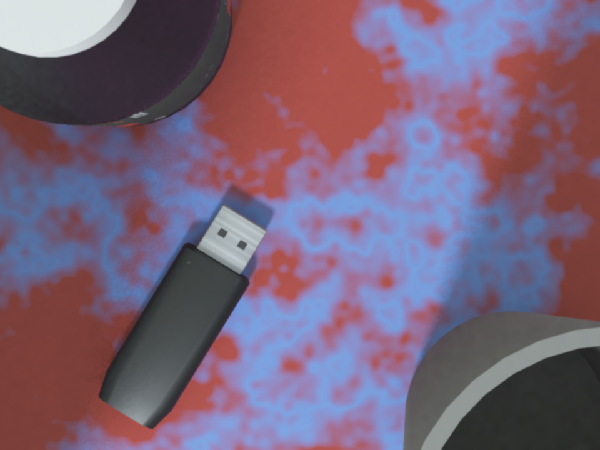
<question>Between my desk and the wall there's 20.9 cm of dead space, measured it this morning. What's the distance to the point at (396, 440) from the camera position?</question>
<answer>36.2 cm.</answer>
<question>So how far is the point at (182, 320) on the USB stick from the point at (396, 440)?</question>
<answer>5.9 cm.</answer>
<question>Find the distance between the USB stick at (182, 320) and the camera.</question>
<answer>35 cm.</answer>
